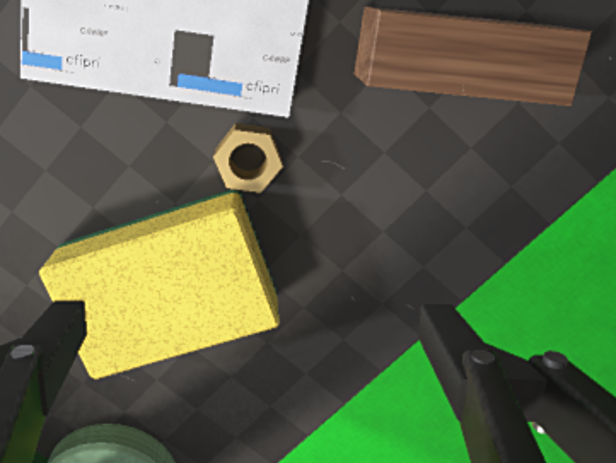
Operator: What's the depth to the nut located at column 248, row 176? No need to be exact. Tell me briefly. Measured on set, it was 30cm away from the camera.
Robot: According to the information above, 30cm.
